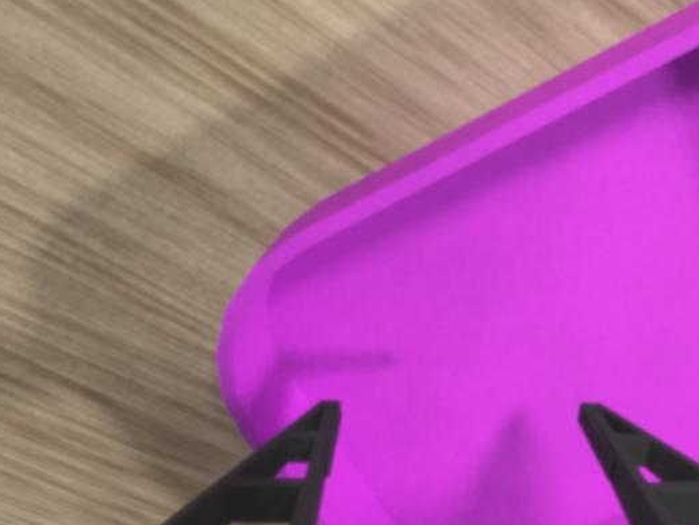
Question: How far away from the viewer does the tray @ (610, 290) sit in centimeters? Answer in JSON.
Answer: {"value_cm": 12.1}

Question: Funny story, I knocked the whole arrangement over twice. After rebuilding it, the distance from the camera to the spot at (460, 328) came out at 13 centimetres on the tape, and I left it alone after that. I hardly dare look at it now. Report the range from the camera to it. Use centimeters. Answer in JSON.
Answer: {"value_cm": 13}

